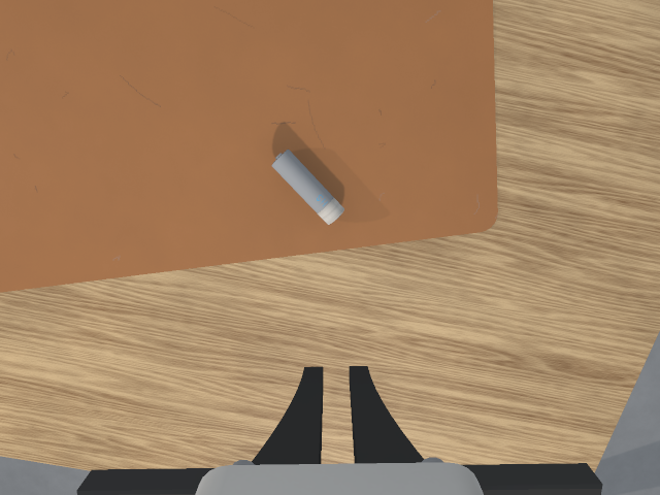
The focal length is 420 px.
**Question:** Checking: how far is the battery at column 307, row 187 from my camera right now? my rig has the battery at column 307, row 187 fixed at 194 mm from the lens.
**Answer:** 194 mm.

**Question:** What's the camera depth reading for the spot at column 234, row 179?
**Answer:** 204 mm.

